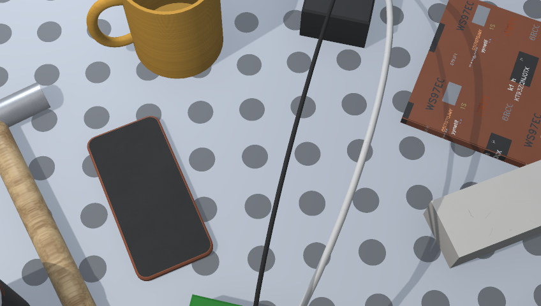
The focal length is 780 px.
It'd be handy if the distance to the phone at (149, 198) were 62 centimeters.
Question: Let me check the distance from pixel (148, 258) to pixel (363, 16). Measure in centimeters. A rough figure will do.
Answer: 30 centimeters

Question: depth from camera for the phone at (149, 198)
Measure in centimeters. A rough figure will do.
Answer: 71 centimeters

